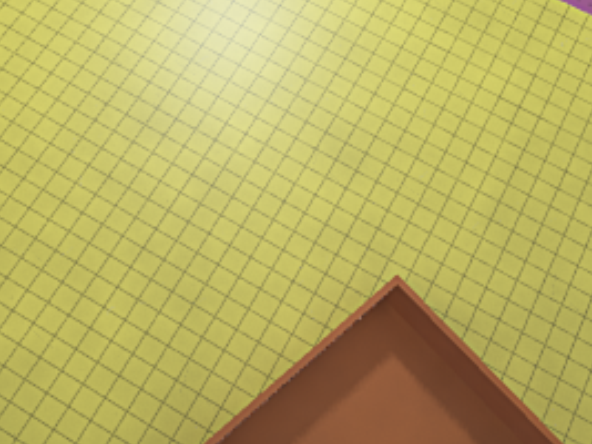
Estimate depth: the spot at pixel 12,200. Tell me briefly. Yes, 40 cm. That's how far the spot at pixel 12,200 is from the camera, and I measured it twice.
Based on your figure, 40 cm.
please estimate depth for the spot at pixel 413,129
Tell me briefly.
46.3 cm.
